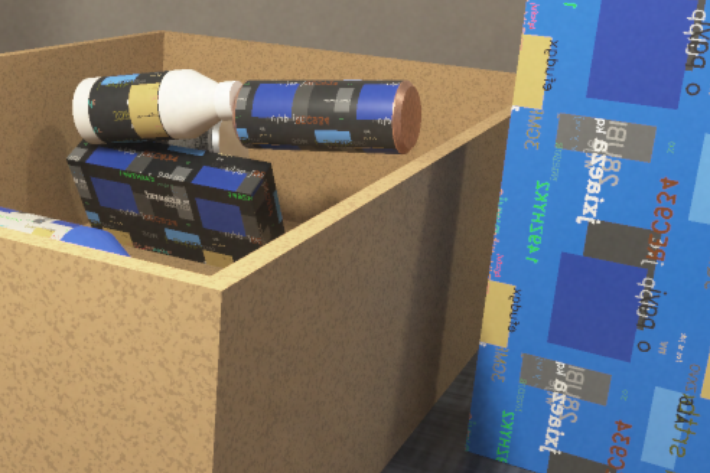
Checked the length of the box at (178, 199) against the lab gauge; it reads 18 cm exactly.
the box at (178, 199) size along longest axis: 18 cm
